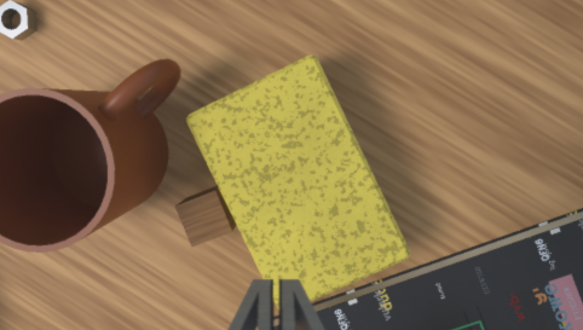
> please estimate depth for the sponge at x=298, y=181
Approximately 24.7cm
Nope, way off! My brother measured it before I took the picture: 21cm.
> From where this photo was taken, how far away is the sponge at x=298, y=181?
21cm
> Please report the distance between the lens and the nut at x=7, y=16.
Approximately 23.6cm
